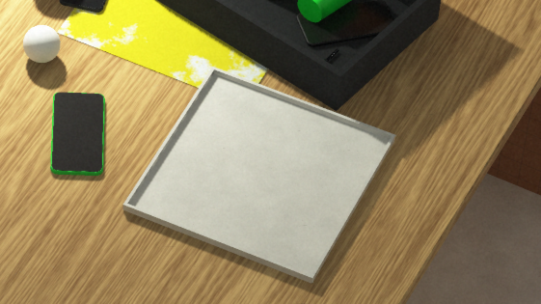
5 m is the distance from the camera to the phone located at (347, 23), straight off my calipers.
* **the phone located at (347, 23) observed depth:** 5 m
